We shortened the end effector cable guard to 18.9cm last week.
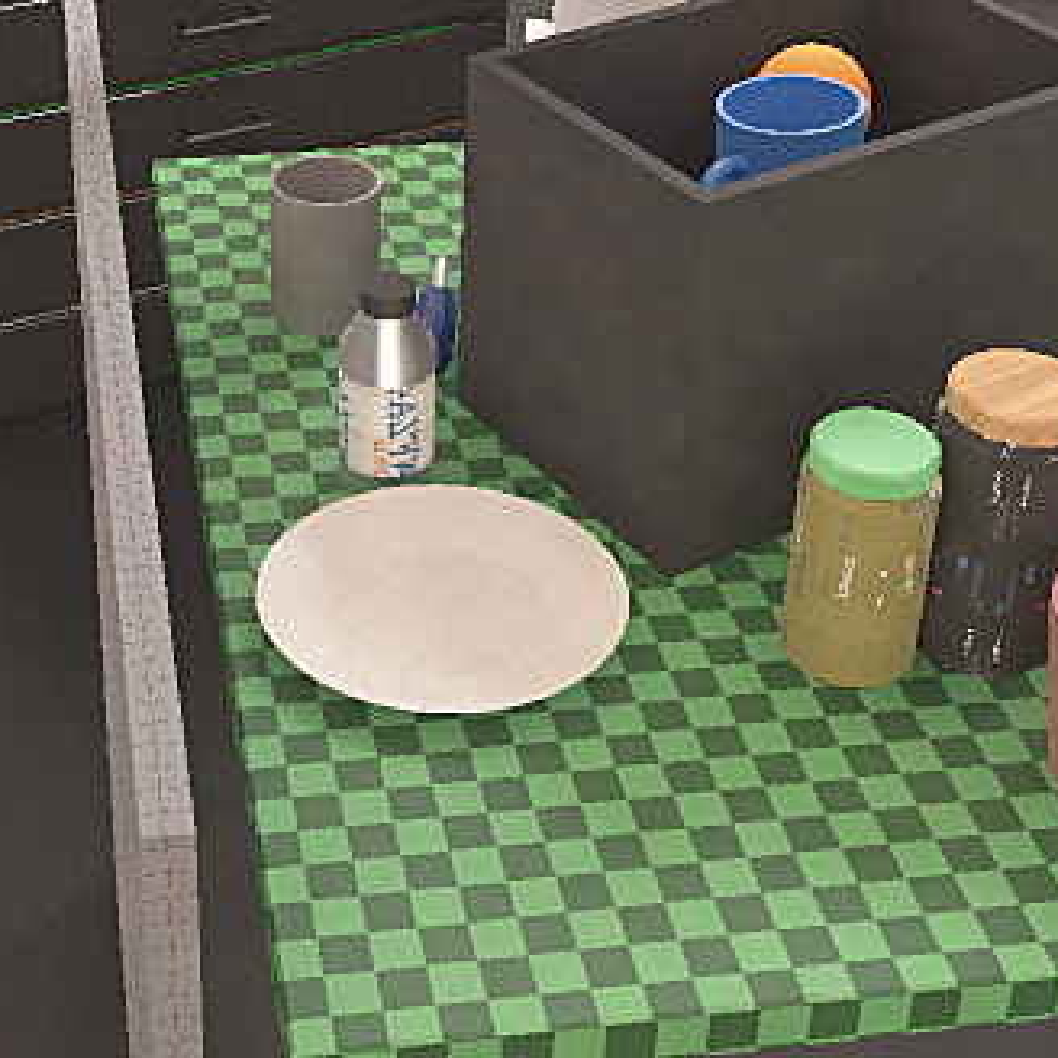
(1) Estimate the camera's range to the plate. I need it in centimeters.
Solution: 115
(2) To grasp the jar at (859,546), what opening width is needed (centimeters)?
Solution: 6.3
